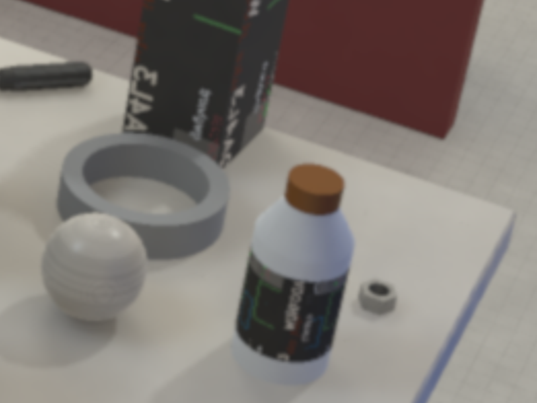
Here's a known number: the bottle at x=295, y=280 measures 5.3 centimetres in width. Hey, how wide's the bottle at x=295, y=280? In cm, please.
5.3 centimetres
